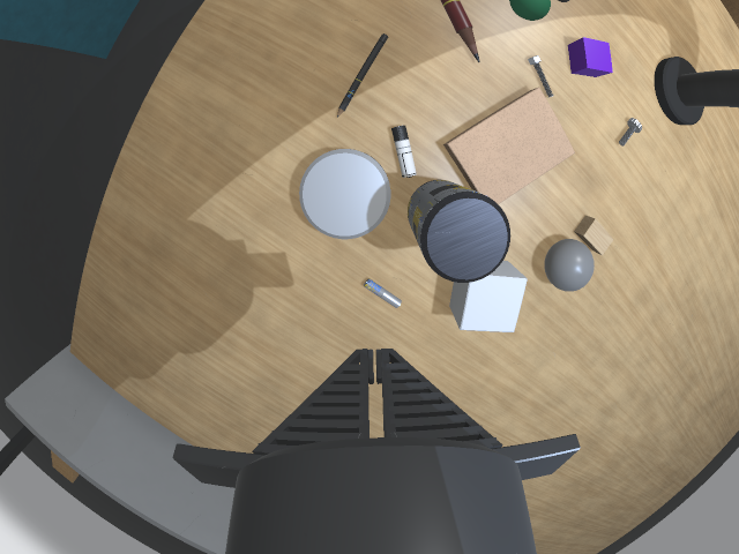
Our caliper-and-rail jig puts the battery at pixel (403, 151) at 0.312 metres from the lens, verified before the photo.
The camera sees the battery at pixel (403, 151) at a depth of 0.312 metres.
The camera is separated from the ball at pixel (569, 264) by 0.306 metres.
